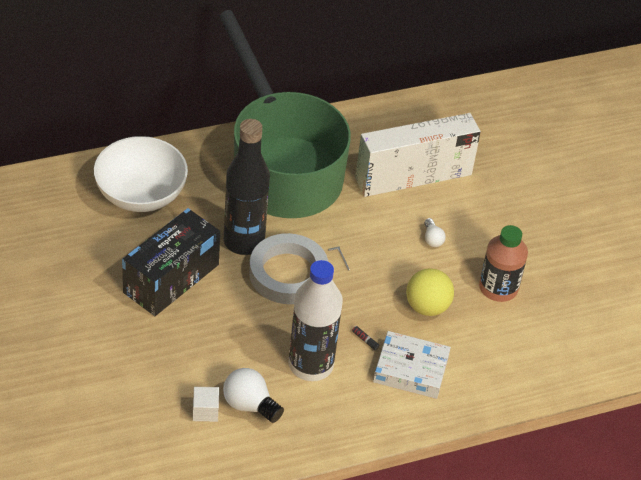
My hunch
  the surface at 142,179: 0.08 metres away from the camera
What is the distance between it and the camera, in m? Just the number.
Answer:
2.52
